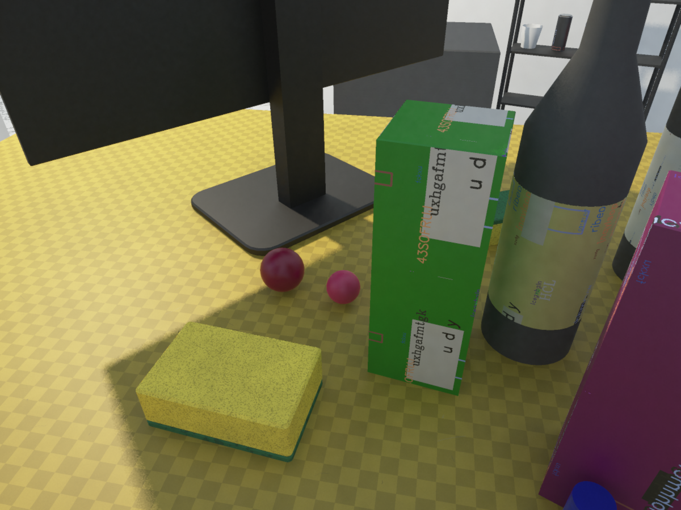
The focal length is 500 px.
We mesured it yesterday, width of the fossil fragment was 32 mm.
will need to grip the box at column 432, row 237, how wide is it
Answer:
72 mm
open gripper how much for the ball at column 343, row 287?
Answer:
31 mm
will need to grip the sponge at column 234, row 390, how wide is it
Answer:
80 mm
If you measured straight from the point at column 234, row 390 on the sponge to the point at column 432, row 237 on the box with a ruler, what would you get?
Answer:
169 mm
